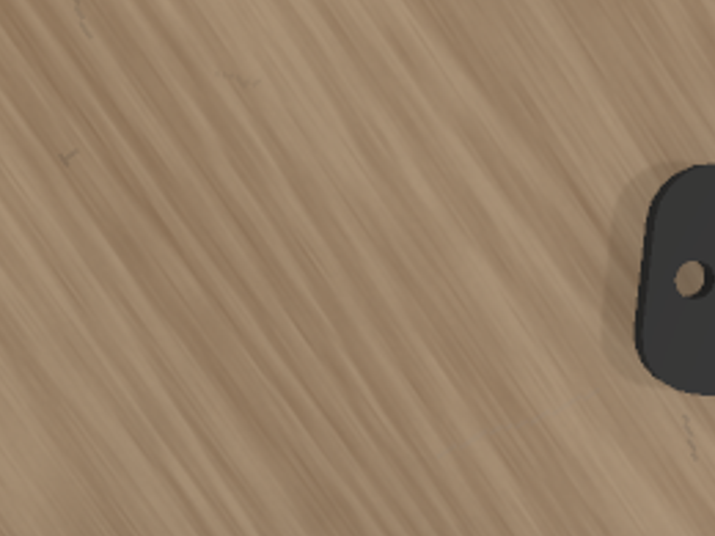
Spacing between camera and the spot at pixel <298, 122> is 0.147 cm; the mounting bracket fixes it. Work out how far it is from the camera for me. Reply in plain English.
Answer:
0.147 cm can't be right. It looks like about 0.147 m.
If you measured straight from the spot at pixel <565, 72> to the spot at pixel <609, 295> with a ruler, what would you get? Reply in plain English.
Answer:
I get 0.024 m.
